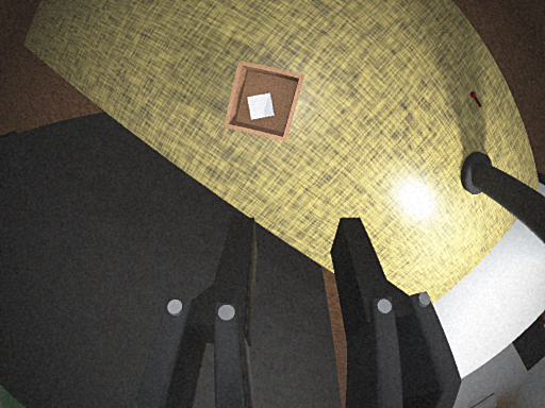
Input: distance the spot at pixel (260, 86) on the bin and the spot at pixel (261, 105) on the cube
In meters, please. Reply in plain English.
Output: The direct distance between the spot at pixel (260, 86) on the bin and the spot at pixel (261, 105) on the cube works out to 0.045 meters.
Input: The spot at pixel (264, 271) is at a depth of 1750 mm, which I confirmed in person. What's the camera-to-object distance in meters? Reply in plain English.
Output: Relative to the camera, the spot at pixel (264, 271) sits at a depth of 1.75 meters.
